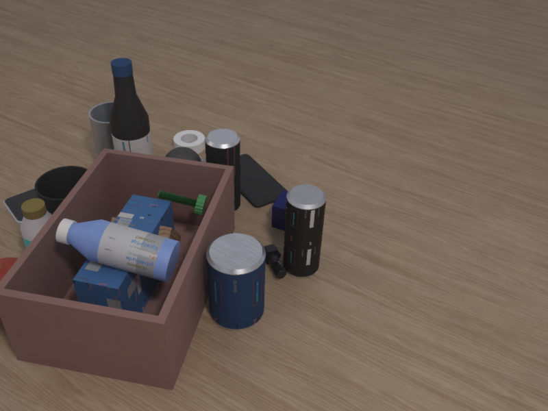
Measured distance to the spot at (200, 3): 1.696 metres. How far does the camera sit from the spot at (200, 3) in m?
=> 1.696 metres
